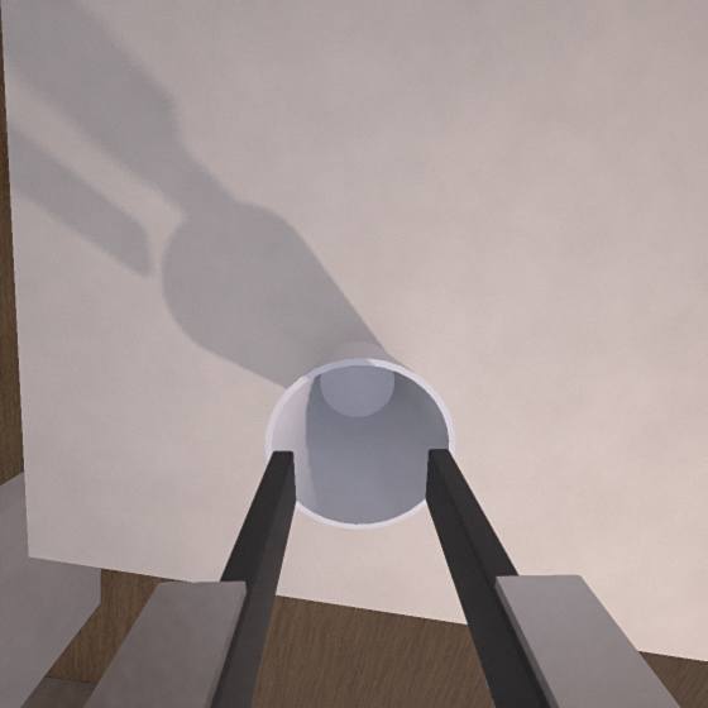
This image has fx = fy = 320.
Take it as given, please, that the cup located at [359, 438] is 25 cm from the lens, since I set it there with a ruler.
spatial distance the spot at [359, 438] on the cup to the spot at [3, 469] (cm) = 211.2
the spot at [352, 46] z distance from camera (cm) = 21.6
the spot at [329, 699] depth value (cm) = 188.1
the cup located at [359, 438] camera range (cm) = 25
